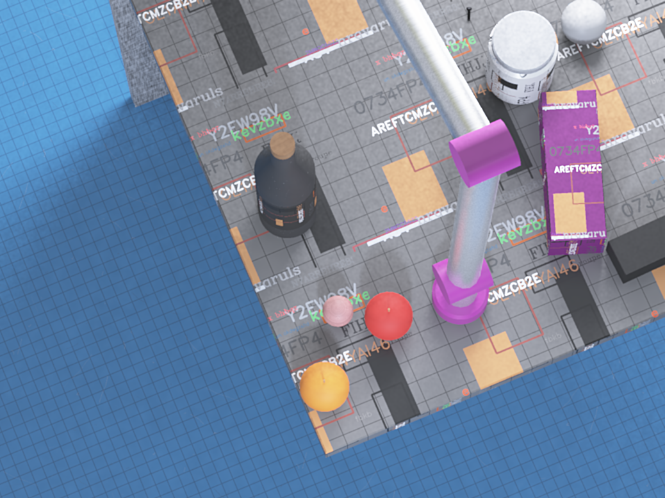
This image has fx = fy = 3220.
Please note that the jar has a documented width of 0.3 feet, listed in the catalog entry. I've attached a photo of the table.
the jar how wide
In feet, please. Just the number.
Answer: 0.3
